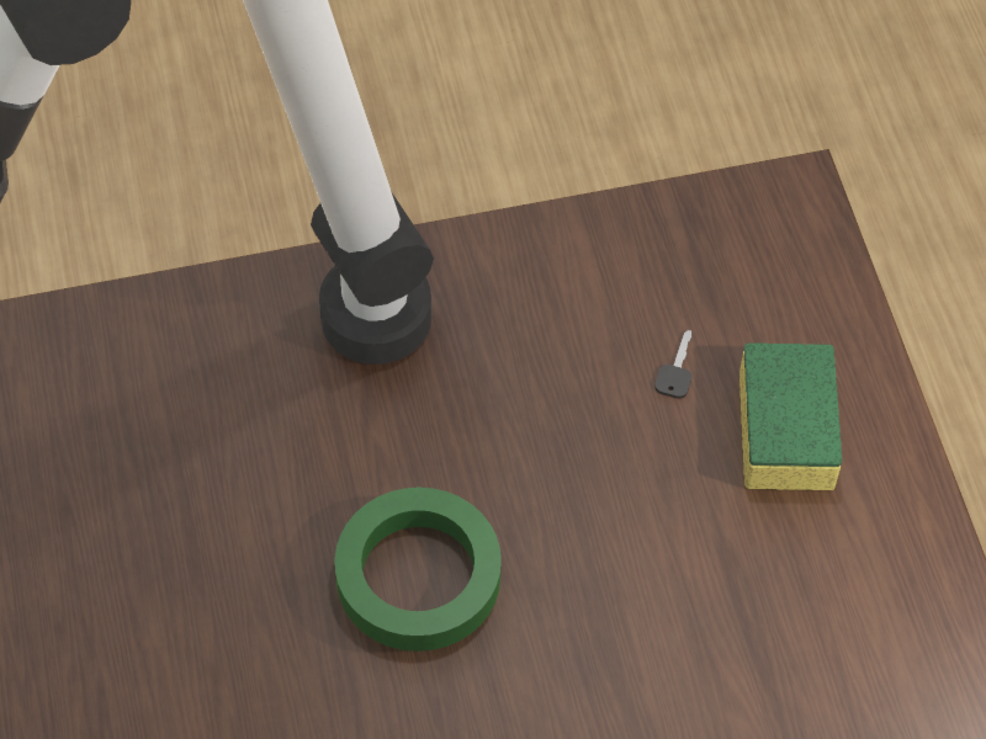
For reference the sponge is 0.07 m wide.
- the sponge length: 0.11 m.
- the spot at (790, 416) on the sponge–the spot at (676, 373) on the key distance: 0.11 m.
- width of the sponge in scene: 0.07 m.
